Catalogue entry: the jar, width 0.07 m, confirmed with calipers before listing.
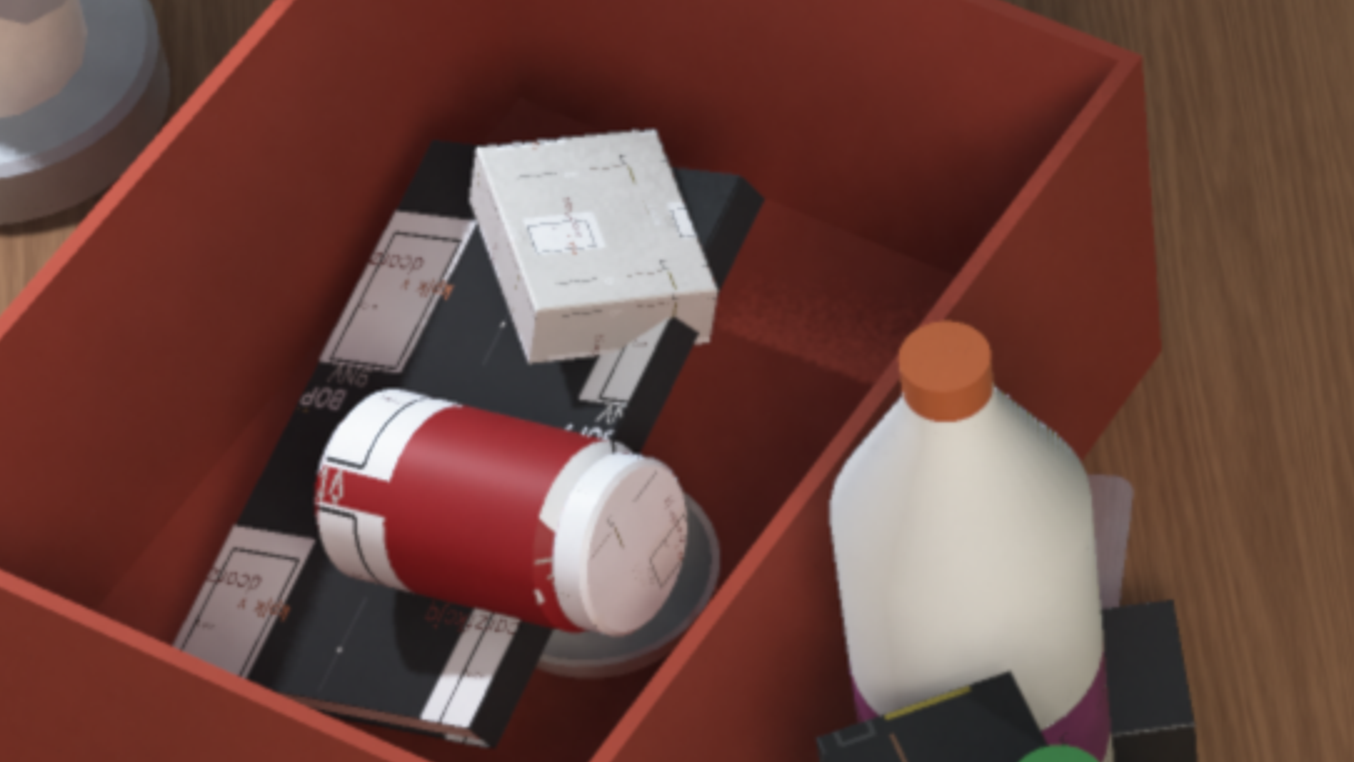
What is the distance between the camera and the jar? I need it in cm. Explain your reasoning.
Real size = 7.0 cm, as given
Endpoints: (477, 609), (524, 420)
Size in pixels = sqrt((524 - 477)^2 + (609 - 420)^2) = 195 px
Focal length: about 6260 px
Depth = focal length * real size / size in pixels = 6260 * 7.0 / 195 = 224.7 cm
